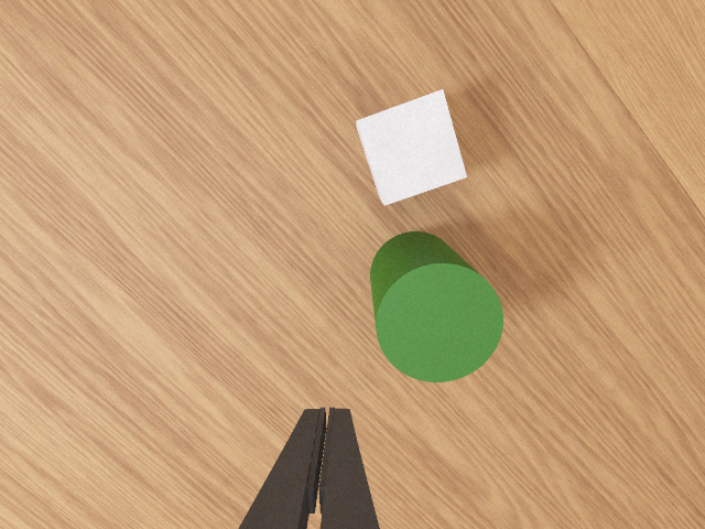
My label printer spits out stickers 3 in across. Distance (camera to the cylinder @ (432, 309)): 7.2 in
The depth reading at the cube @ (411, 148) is 8.1 in.
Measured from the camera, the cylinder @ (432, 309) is 7.2 in away.
